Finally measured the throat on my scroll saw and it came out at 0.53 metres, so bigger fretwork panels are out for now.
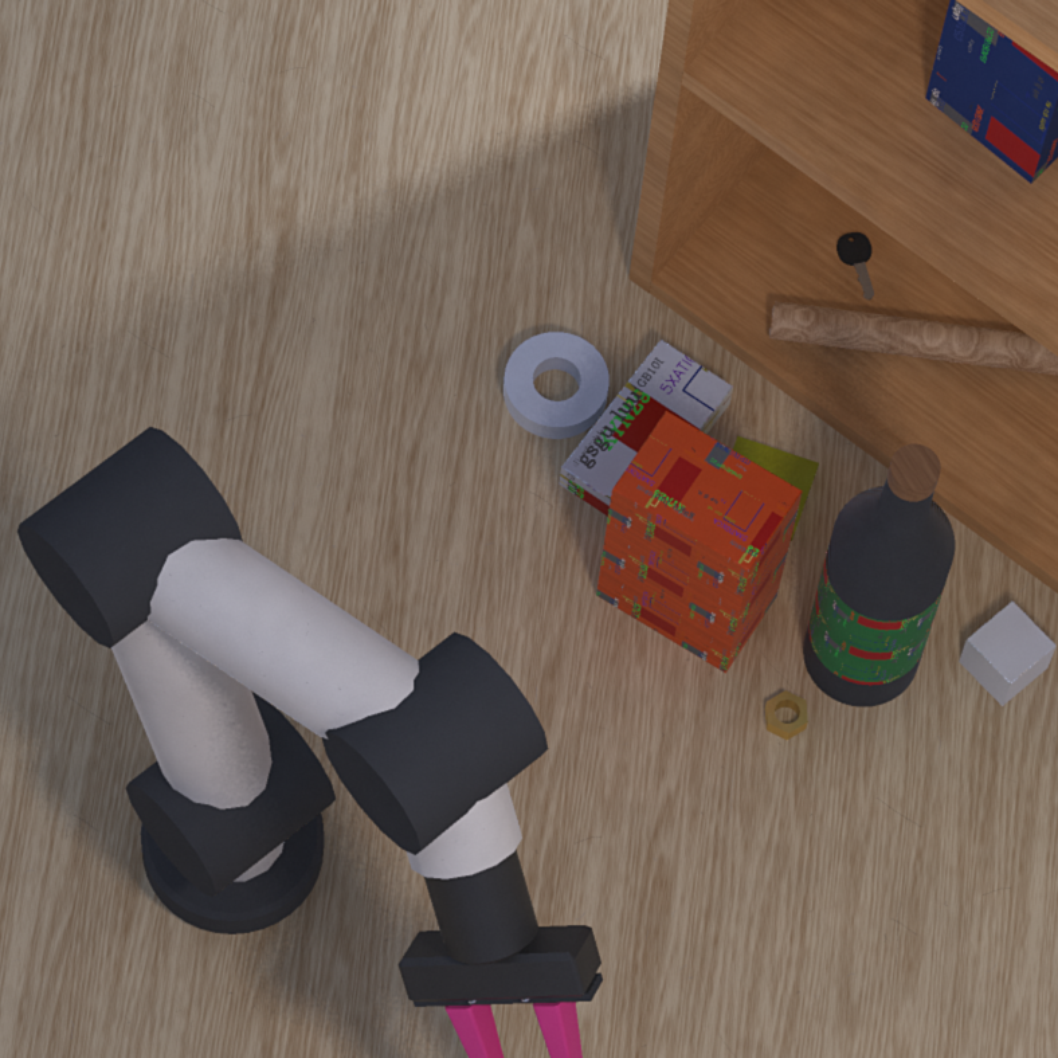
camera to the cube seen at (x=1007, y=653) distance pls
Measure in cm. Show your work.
Physical span: about 5.2 cm
Endpoints: (978, 682), (1035, 625)
Span in the image = sqrt((1035 - 978)^2 + (682 - 625)^2) = 81 px
Focal length: about 4830 px
Depth = focal length * physical span / span in the image = 4830 * 5.2 / 81 = 310.1 cm
